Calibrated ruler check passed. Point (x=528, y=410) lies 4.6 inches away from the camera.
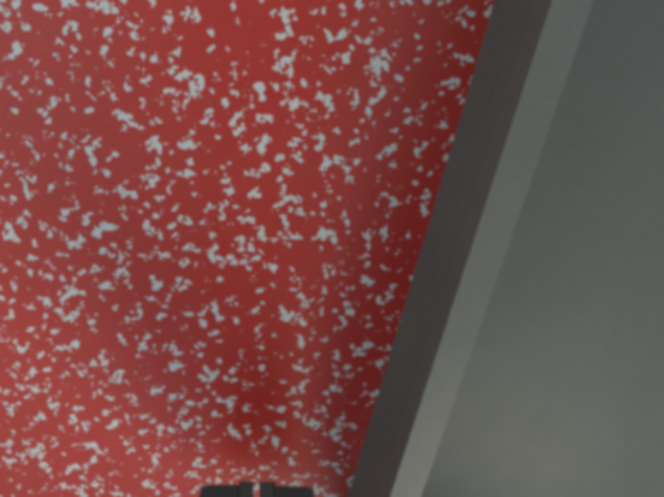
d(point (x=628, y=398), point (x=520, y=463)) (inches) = 0.8
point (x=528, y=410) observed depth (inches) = 4.6
